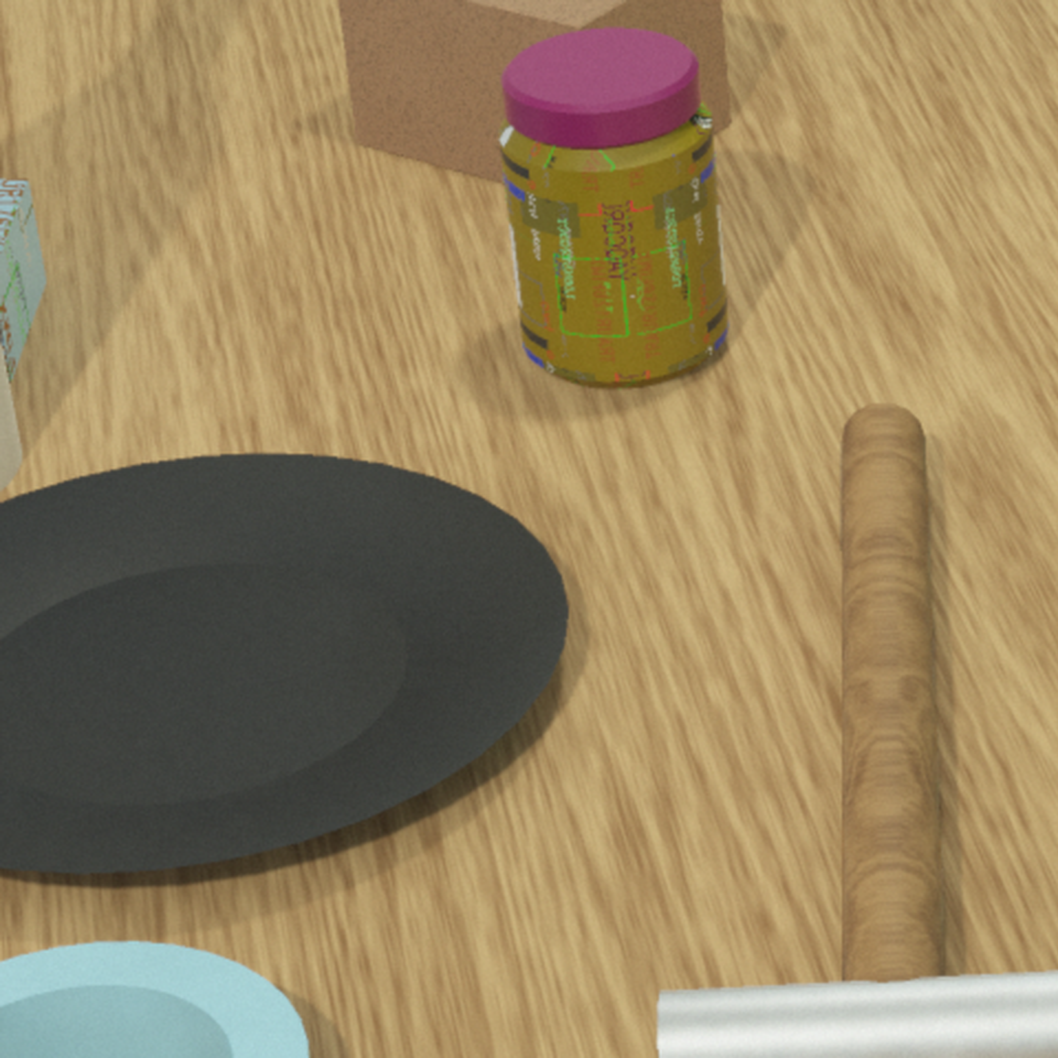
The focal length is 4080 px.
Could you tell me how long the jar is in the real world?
approximately 11.1cm
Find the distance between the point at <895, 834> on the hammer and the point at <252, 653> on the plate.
approximately 22.6cm
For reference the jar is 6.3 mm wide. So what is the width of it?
Roughly 6.3cm. The 6.3 mm figure must have the wrong number or unit.
